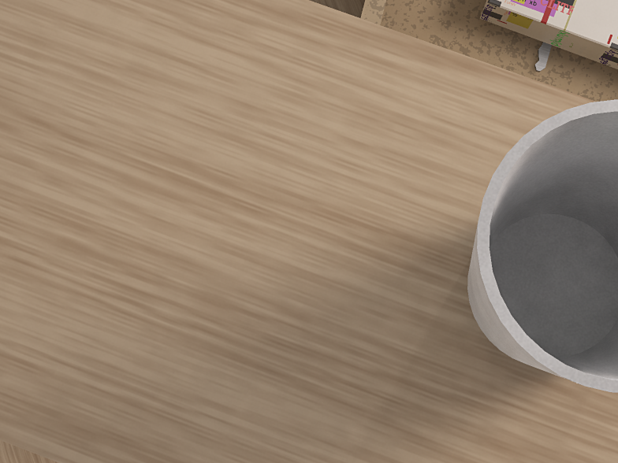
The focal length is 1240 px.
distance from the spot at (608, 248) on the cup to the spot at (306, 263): 94 mm
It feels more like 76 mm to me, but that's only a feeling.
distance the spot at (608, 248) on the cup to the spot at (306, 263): 94 mm
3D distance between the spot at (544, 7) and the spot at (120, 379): 406 mm
